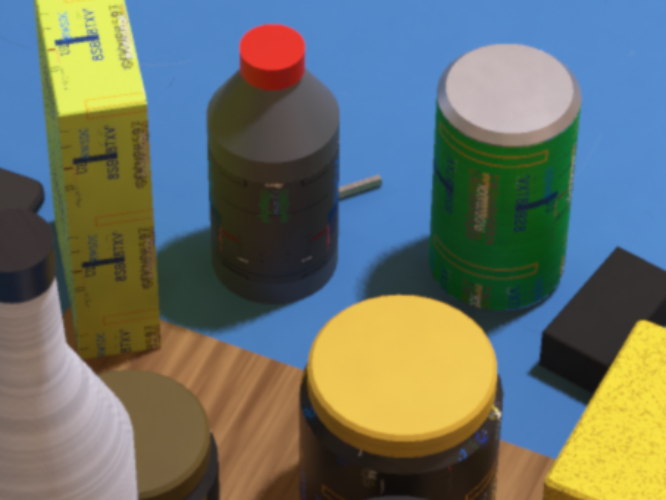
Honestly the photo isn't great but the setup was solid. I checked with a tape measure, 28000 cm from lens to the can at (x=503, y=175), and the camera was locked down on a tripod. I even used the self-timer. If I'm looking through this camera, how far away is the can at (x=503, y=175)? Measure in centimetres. I think there's been a mix-up: it looks like 129.4 cm, not 28000 cm.
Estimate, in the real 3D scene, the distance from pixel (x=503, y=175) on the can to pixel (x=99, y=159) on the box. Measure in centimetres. Approximately 18.6 cm.
